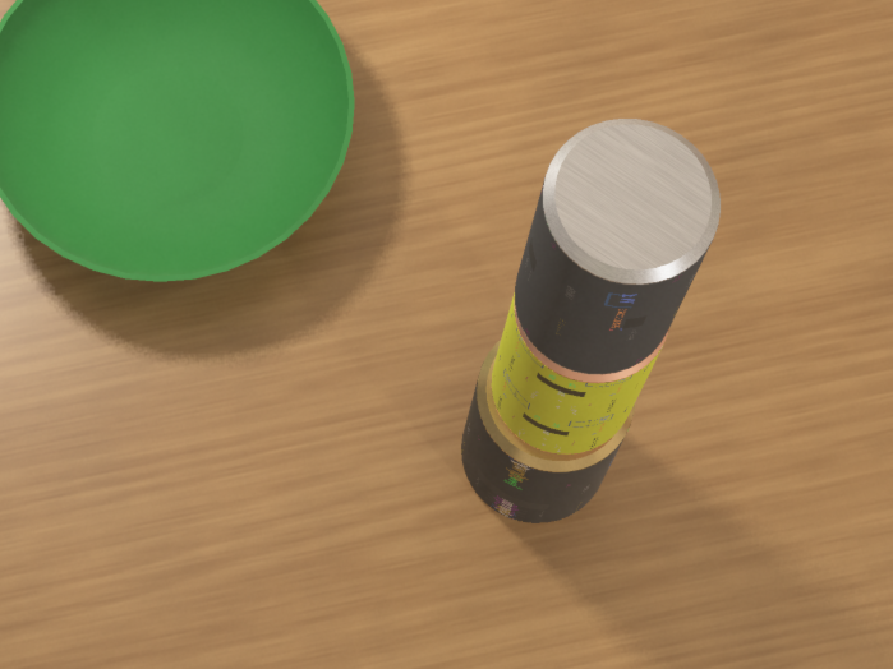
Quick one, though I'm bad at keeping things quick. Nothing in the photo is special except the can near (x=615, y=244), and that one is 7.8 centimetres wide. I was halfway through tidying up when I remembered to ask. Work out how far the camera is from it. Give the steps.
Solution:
True size ≈ 7.8 cm (from the question)
Edge pixels: (537, 209), (690, 284)
Apparent size = √((690 - 537)² + (284 - 209)²) = 170 px
Focal length ≈ 2370 px
Depth = focal length × true size / apparent size = 2370 × 7.8 / 170 = 108.7 cm
